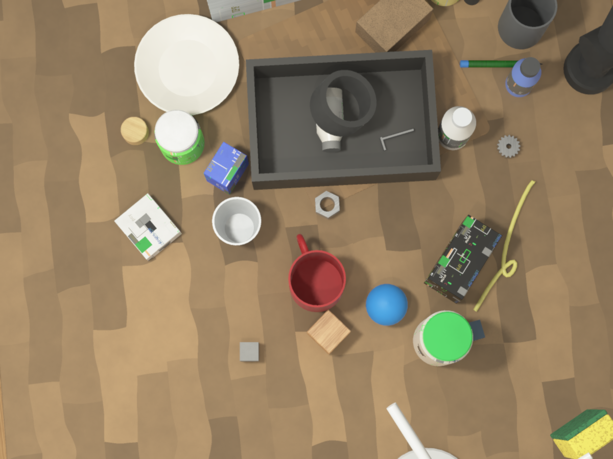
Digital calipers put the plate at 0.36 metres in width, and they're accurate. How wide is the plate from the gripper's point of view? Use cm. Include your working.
Actual size = 36.0 cm, as given
No estimate is needed, so the answer is 36.0 cm.
